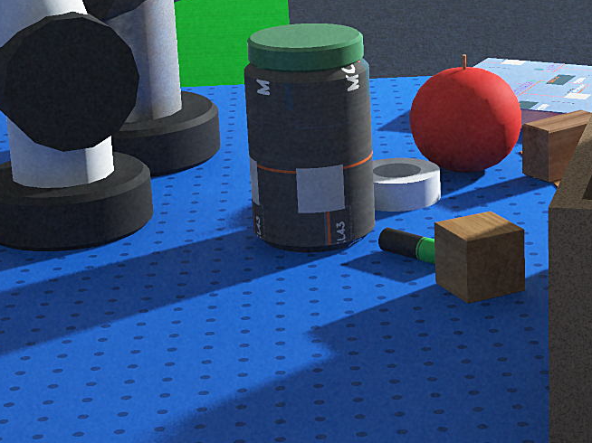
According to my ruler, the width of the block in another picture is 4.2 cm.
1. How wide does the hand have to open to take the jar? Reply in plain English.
That'd be about 7.4 cm.
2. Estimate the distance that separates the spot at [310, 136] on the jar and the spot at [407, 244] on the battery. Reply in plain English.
roughly 8.6 cm
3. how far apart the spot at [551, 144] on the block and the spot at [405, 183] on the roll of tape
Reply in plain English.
About 11 cm apart.
